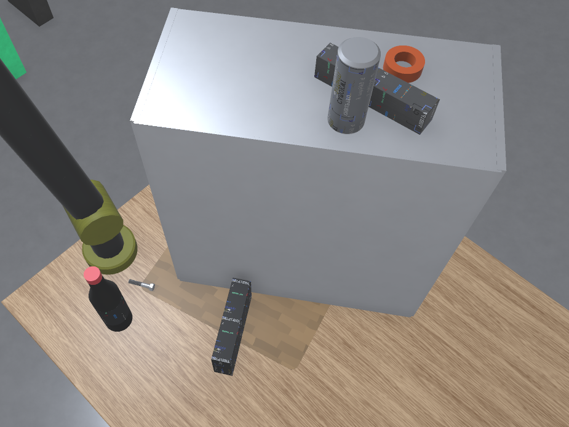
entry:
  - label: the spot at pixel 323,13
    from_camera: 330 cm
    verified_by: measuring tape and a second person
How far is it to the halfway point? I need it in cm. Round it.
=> 165
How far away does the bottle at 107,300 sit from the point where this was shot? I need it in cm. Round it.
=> 119
